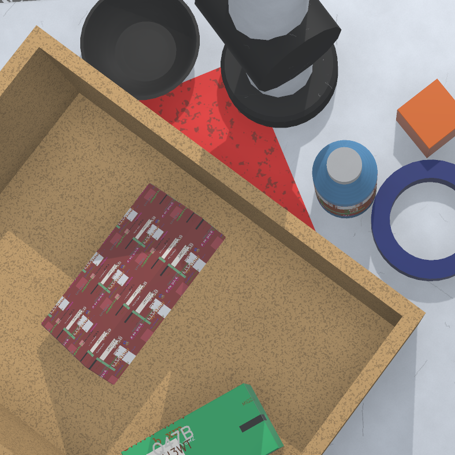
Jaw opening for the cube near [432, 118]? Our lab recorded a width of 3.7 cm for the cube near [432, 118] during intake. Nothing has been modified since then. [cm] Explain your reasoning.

Actual size = 3.7 cm (given)
So the width is 3.7 cm.
